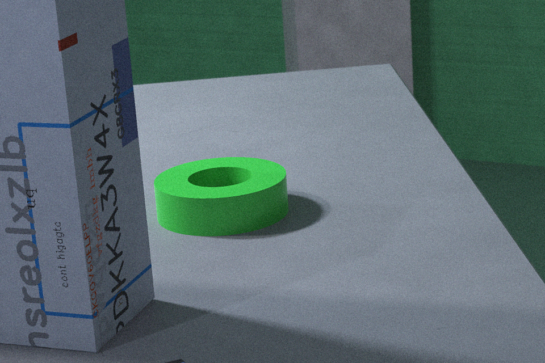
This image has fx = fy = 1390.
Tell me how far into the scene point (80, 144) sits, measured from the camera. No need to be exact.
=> 20 inches
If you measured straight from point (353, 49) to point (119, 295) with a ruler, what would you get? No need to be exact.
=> 100 inches
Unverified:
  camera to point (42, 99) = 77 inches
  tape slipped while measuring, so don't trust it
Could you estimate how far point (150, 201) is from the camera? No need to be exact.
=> 28 inches
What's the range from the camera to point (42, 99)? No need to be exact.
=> 20 inches
